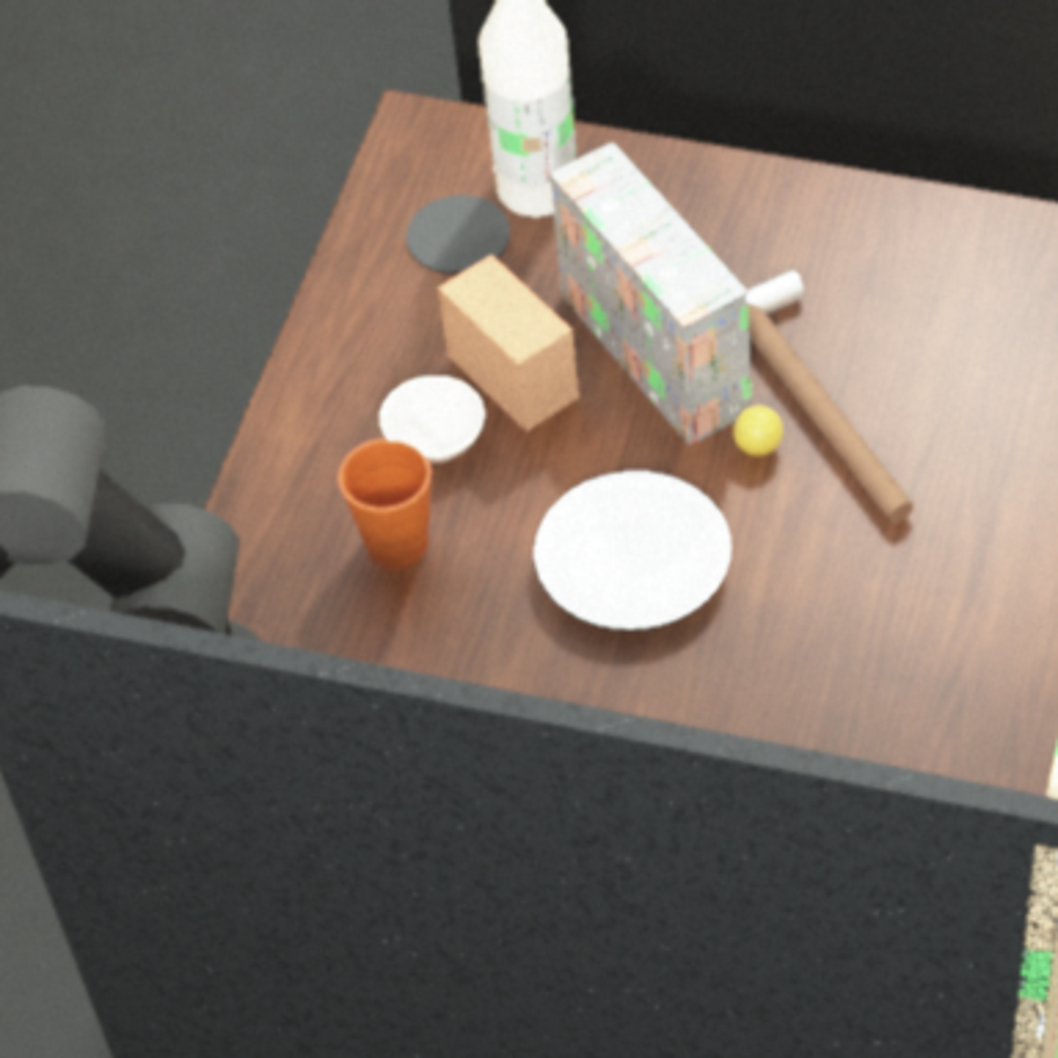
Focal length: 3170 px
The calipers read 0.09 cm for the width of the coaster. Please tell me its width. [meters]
I think there's been a mix-up: it looks like 0.09 m, not 0.09 cm.

